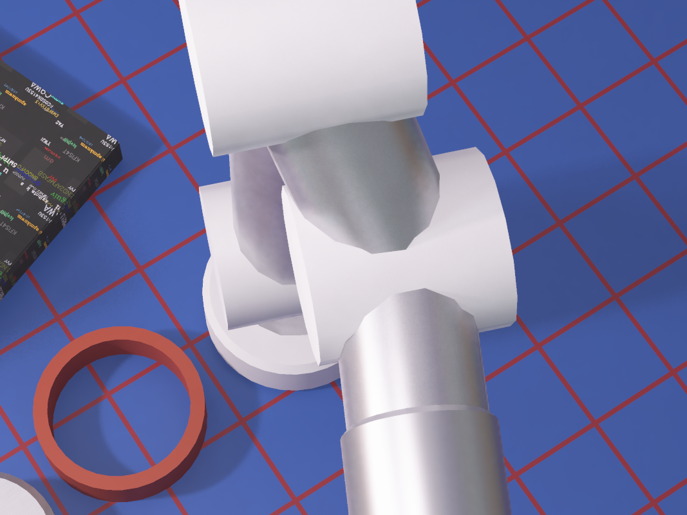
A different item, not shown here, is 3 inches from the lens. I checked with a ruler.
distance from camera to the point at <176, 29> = 46 inches
